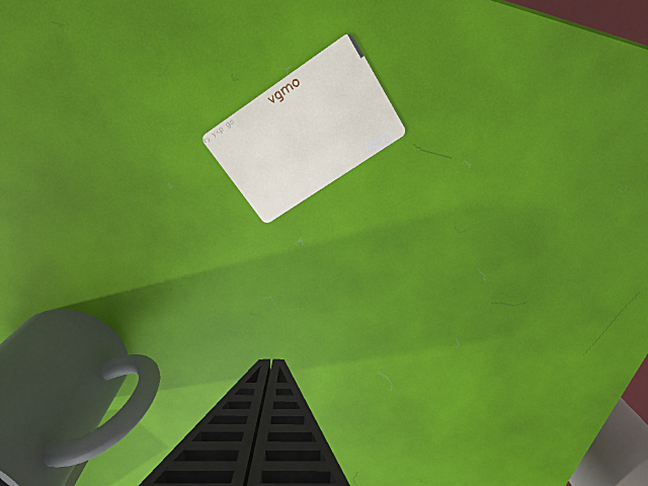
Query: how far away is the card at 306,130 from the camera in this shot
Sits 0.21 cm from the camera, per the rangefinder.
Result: 0.21 cm can't be right. It looks like about 0.21 m.
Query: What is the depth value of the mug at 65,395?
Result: ~0.2 m.
